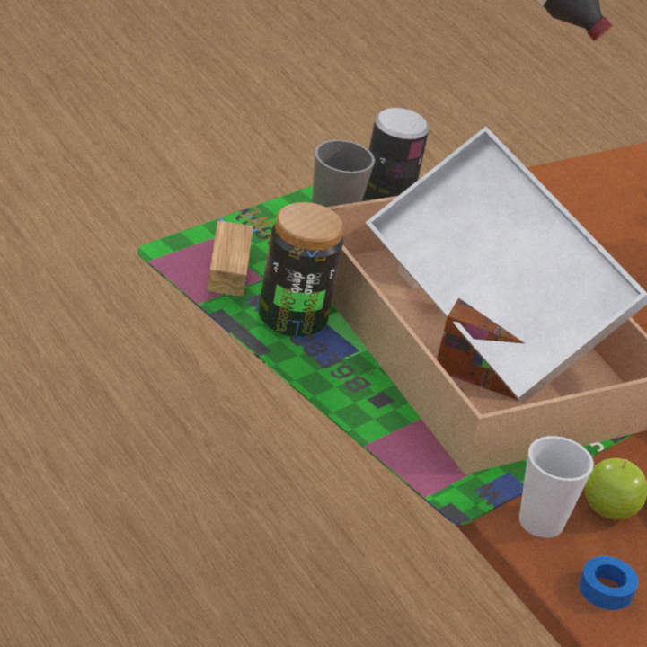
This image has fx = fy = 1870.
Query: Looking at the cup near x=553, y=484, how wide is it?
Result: Approx. 0.06 meters.
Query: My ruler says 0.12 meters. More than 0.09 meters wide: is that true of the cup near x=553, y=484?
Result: Yep.
